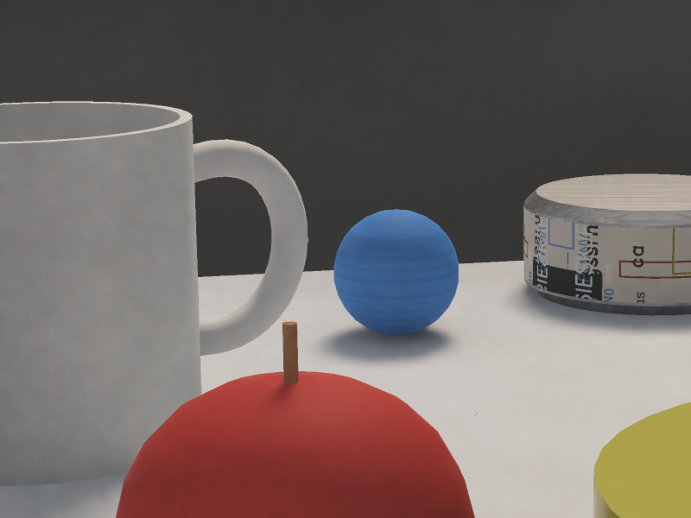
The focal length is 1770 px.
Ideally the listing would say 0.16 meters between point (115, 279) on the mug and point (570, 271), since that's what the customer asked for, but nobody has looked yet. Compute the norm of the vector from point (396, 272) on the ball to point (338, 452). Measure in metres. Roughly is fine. Around 0.26 meters.
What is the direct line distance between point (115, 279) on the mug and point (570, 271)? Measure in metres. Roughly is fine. Around 0.21 meters.
